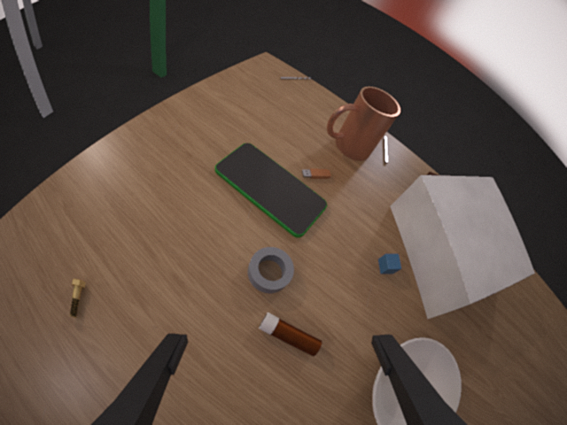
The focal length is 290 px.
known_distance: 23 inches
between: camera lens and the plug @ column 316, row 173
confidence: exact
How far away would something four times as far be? 92 inches
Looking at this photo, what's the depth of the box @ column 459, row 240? Roughly 17.8 inches
